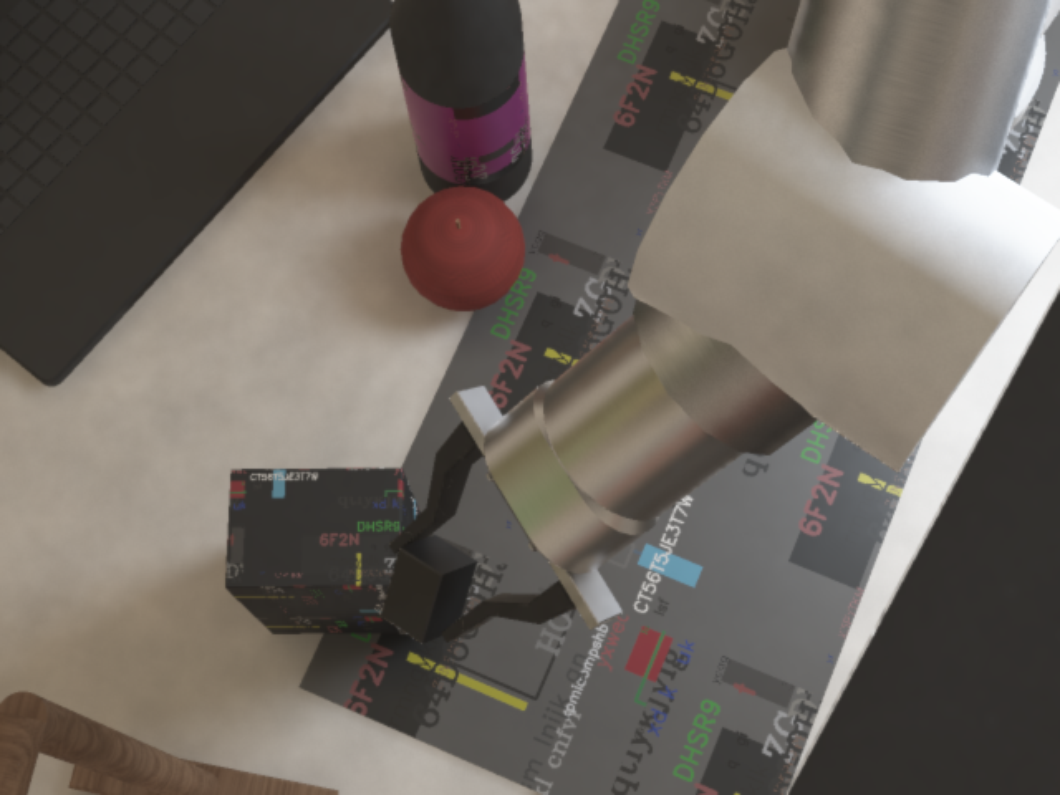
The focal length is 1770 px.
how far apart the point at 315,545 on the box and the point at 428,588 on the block About 19.8 centimeters.
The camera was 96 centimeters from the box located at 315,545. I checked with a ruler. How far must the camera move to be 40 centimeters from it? 56 centimeters.
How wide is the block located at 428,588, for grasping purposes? About 3.4 centimeters.
